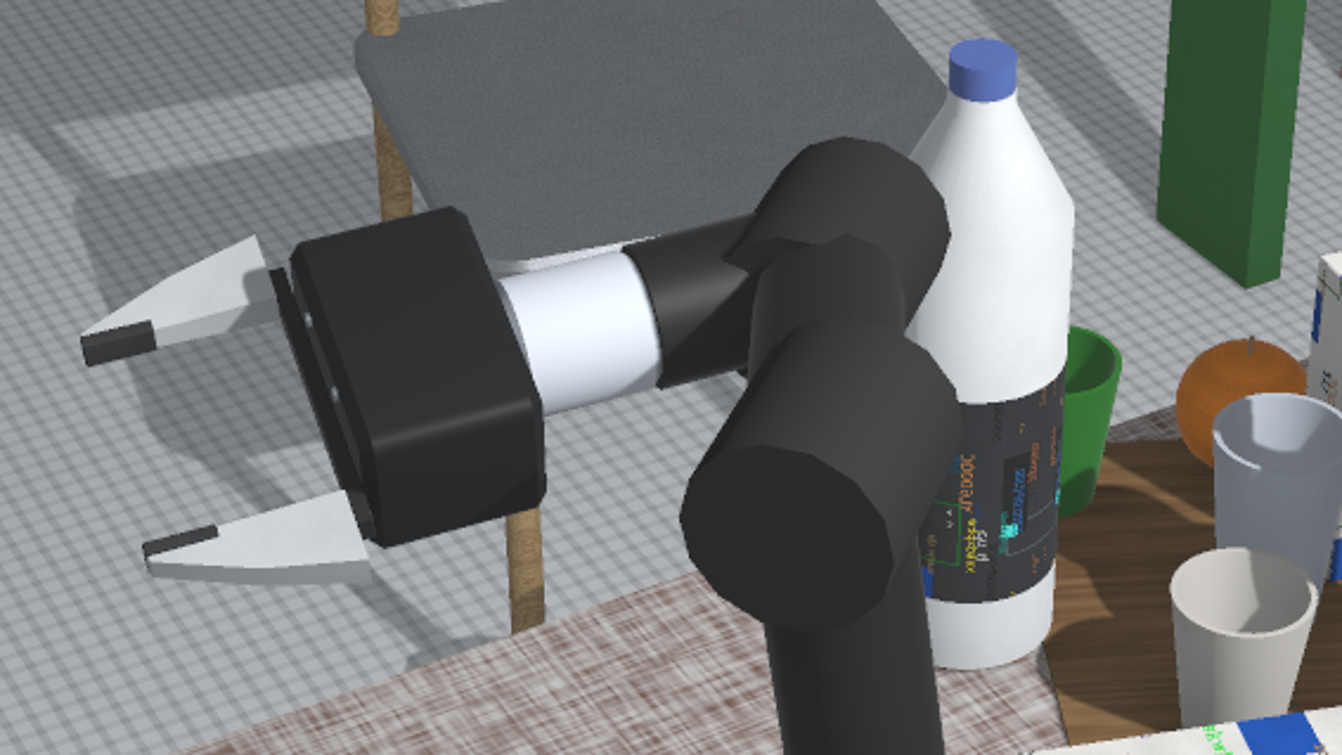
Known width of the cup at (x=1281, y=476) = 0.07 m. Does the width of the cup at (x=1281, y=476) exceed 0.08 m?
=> no
